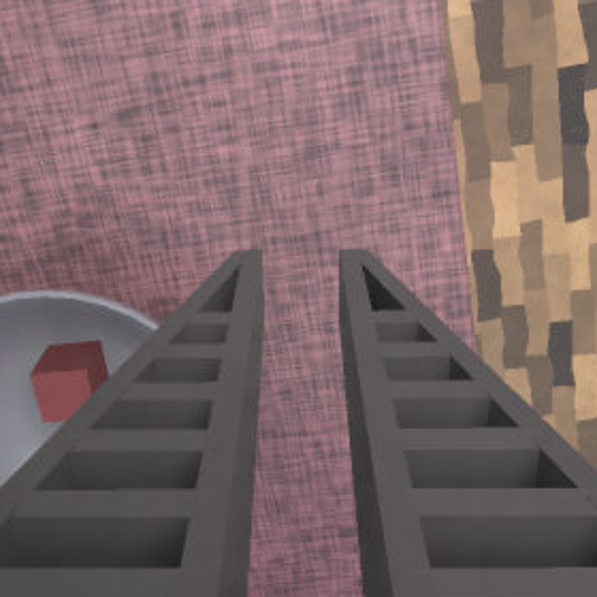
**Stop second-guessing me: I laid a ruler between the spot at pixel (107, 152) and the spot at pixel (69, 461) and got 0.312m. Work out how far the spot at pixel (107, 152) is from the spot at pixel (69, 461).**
0.312m

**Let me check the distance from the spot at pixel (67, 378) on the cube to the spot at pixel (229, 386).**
about 0.321m

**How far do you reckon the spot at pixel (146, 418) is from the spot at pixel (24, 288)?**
about 0.342m

